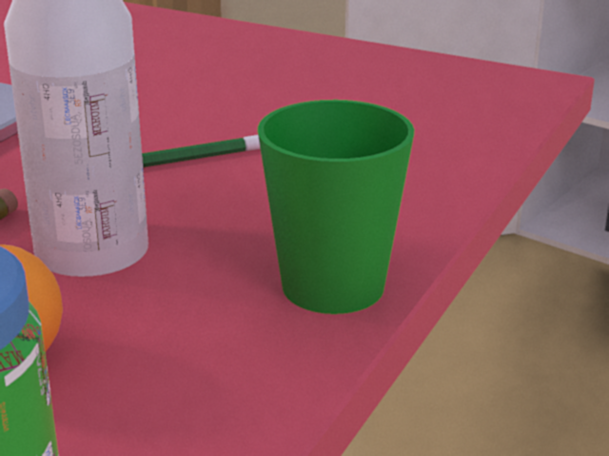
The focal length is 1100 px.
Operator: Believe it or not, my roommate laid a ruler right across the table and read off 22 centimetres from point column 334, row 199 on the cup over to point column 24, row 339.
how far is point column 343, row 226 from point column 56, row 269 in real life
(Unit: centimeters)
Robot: 16.8 centimetres
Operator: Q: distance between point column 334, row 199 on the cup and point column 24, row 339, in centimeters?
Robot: 22 centimetres
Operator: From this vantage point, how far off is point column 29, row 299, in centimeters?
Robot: 49.2 centimetres
